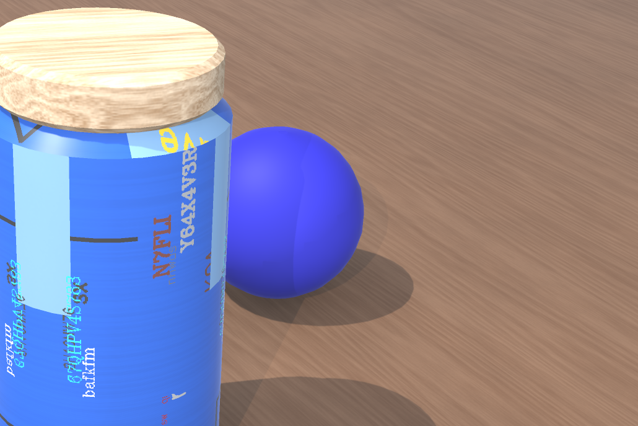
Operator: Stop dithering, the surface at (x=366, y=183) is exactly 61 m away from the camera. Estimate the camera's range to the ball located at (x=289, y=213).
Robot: Roughly 46 cm
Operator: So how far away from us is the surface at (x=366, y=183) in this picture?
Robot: It looks closer to 60.7 cm, so I'd double-check that 61 m.
